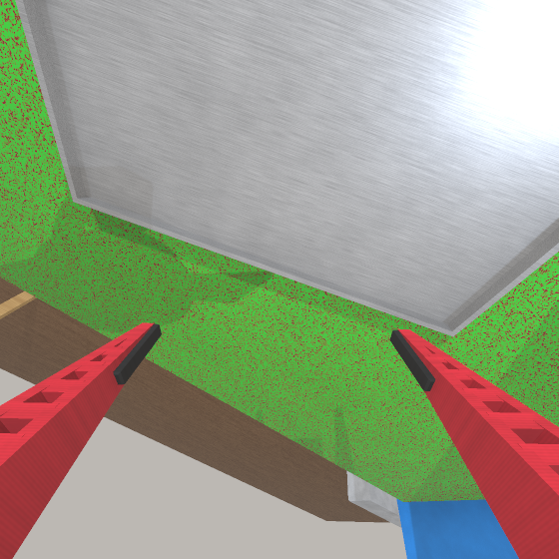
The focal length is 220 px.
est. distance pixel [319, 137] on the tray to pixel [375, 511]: 165.6 cm
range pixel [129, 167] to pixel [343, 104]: 12.9 cm
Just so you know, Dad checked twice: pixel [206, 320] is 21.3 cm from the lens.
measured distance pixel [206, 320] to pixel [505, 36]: 24.1 cm
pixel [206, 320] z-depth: 21.3 cm
